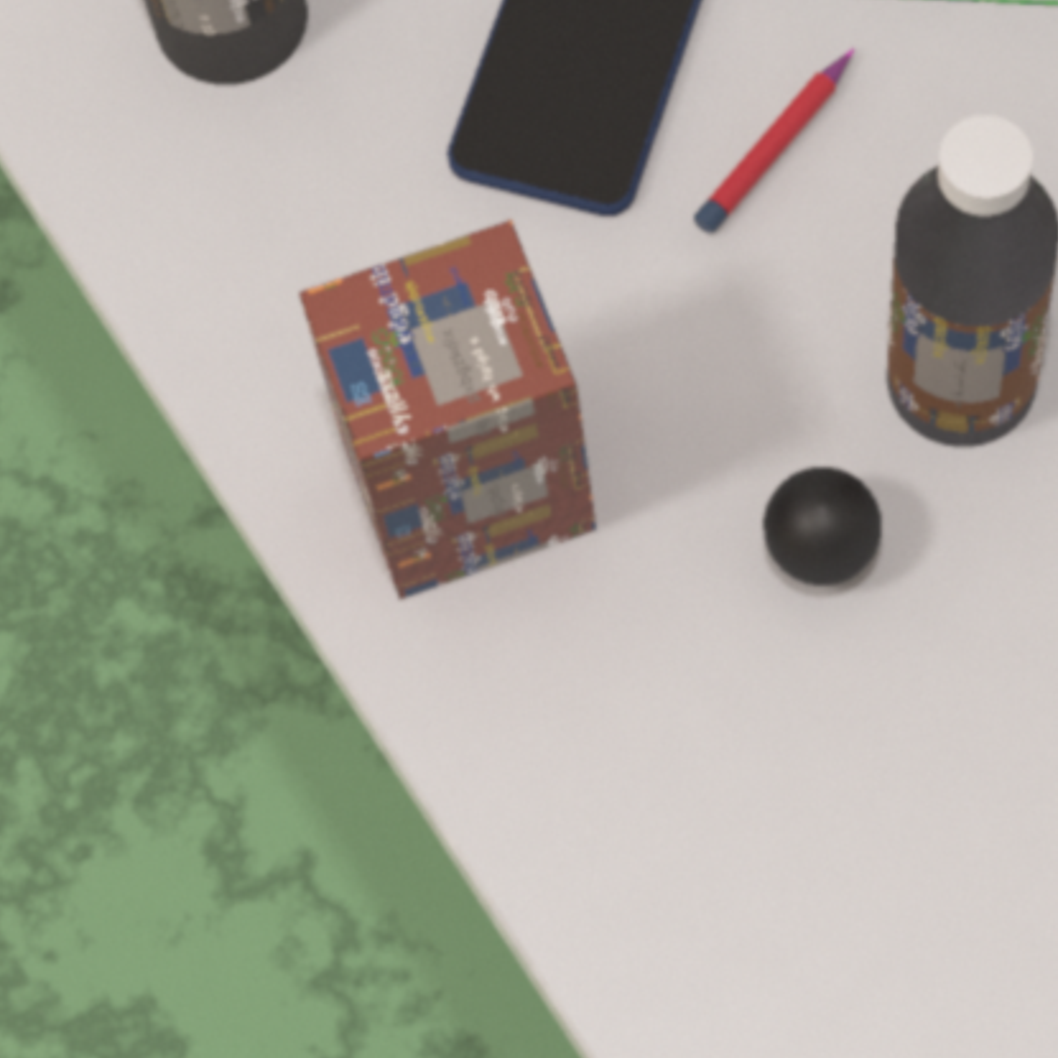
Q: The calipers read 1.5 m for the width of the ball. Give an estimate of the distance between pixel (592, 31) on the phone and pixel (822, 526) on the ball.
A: Roughly 0.24 m.
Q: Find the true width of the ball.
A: About 0.04 m, going by the photo. Is 1.5 m a typo?
